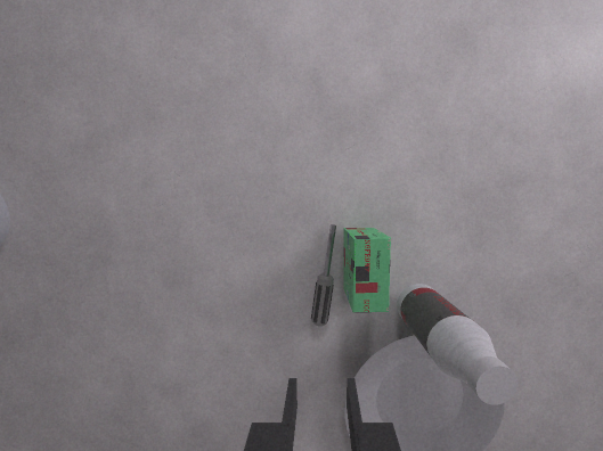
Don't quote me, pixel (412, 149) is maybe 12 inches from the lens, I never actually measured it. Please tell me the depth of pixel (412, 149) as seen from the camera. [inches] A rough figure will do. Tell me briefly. Roughly 14 inches.
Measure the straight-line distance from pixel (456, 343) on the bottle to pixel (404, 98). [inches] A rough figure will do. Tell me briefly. Somewhere around 10 inches.
